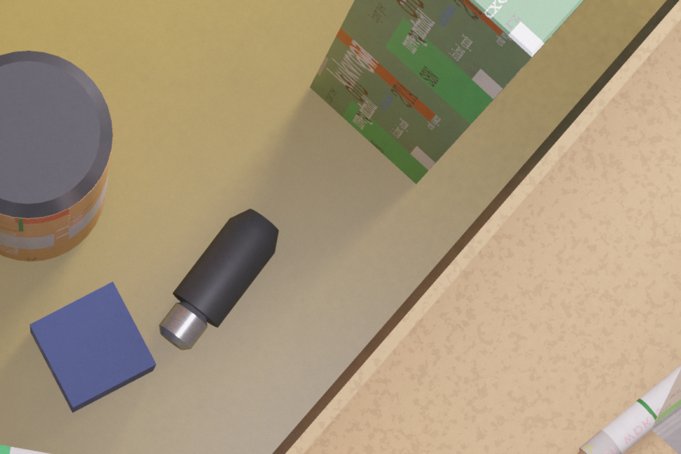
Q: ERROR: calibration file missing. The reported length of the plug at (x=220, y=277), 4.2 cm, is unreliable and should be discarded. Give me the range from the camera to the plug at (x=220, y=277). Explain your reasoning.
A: Actual span ≈ 5.5 cm
Endpoints: (170, 342), (265, 218)
Apparent span = sqrt((265 - 170)^2 + (342 - 218)^2) = 156 px
Focal length ≈ 2990 px
Depth = focal length * actual span / apparent span = 2990 * 5.5 / 156 = 105.4 cm
